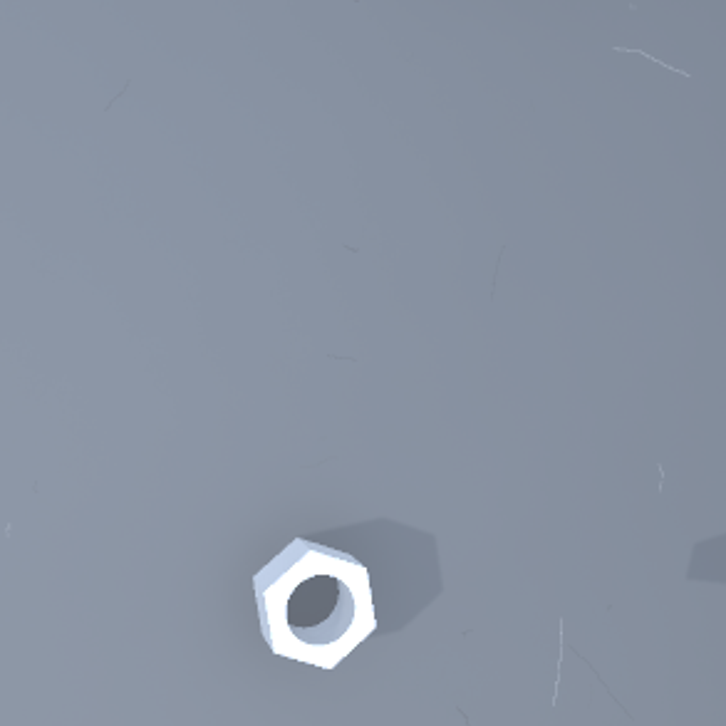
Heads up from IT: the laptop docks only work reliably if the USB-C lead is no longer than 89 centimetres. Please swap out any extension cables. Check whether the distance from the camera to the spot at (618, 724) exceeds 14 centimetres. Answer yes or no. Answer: Yes.
